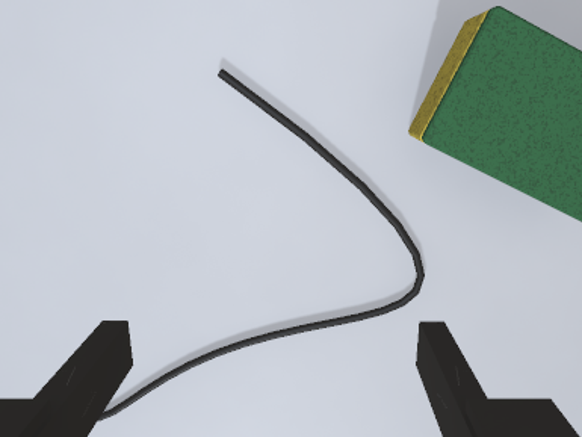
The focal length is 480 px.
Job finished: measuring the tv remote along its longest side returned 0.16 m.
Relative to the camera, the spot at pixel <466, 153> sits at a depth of 0.194 m.
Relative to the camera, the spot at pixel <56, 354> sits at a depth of 0.276 m.
